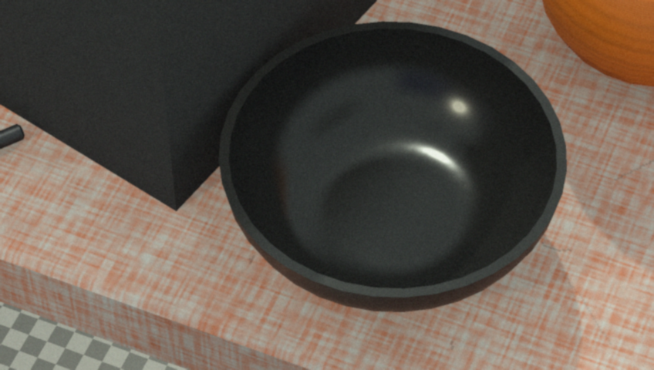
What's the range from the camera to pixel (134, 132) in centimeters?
61.9 centimetres
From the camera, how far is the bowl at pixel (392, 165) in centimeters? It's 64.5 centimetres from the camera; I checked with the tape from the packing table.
64.5 centimetres
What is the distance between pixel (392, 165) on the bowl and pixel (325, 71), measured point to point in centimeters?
3.7 centimetres
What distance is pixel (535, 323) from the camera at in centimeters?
61.4 centimetres
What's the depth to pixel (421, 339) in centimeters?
61.1 centimetres
